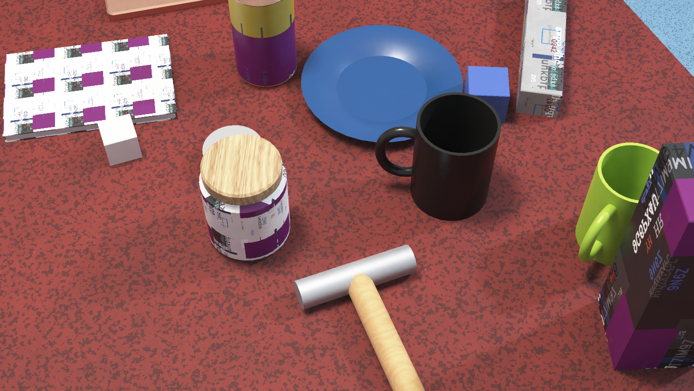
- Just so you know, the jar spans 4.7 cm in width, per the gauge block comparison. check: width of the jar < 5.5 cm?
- yes
